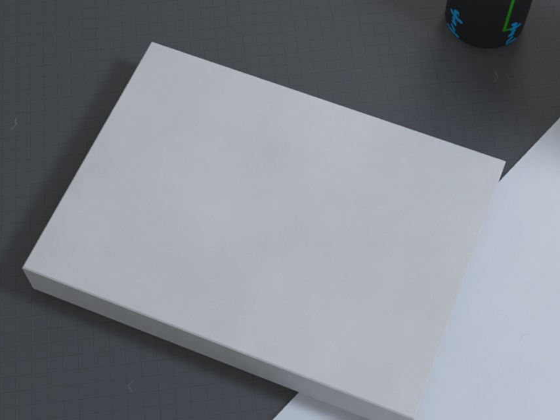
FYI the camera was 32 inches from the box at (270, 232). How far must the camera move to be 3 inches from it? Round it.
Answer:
29 inches
